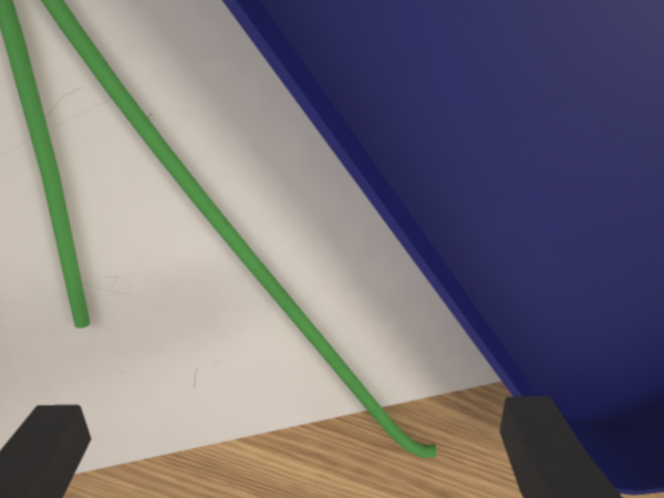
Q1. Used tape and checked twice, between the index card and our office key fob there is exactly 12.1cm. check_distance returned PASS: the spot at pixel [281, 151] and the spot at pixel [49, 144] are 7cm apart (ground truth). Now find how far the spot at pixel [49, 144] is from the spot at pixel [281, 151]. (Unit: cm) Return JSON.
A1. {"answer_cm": 7}

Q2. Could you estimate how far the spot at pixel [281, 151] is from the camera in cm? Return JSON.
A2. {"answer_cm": 17.2}

